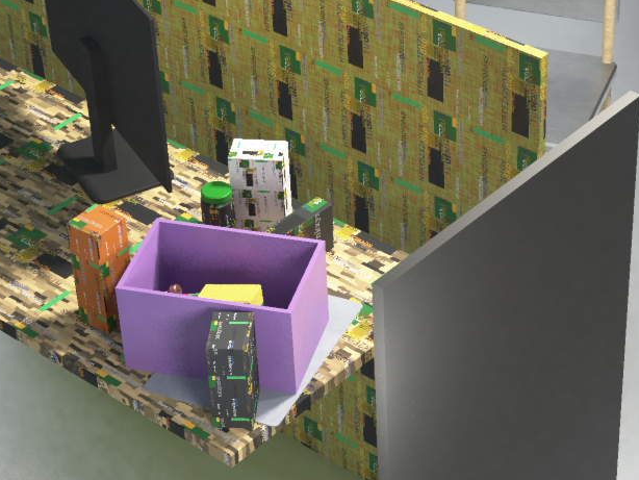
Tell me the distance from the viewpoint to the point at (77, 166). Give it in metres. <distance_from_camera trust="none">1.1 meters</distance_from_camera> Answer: 3.81
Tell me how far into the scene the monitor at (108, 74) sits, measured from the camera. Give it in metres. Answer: 3.65
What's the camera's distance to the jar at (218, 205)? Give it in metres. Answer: 3.53
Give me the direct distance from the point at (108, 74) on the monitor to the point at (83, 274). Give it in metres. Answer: 0.47
